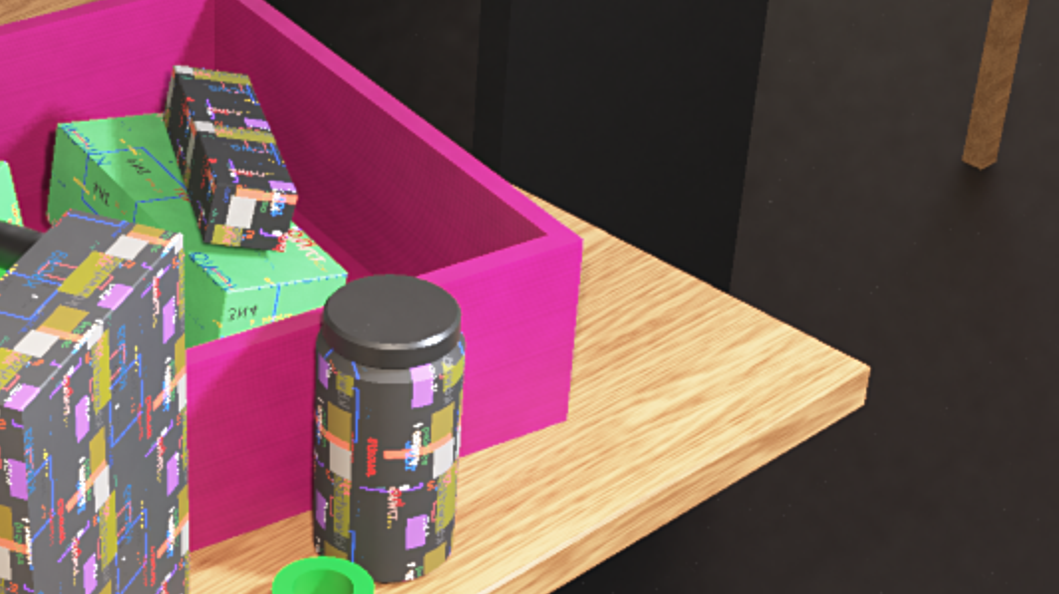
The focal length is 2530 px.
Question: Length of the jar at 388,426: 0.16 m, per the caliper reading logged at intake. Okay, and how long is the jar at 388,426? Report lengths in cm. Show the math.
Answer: Actual size ≈ 16.0 cm (as stated)
No estimate is needed, so the answer is 16.0 cm.
